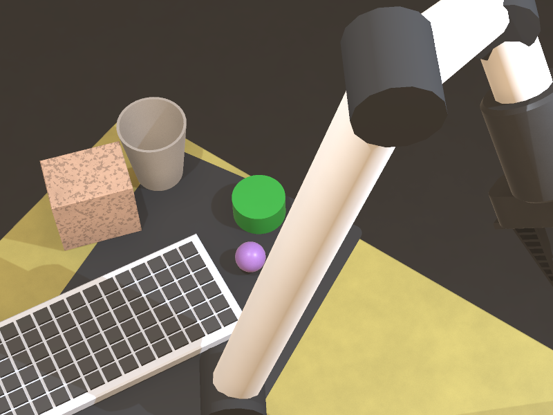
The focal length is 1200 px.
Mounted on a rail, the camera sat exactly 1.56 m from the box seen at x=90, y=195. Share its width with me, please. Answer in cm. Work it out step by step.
Distance from the camera ≈ 156.0 cm (your figure)
Endpoints: (50, 206), (131, 185)
Apparent span = √((131 - 50)² + (206 - 185)²) = 84 px
Actual span = distance from the camera · apparent span / focal length = 156.0 · 84 / 1200 = 10.9 cm
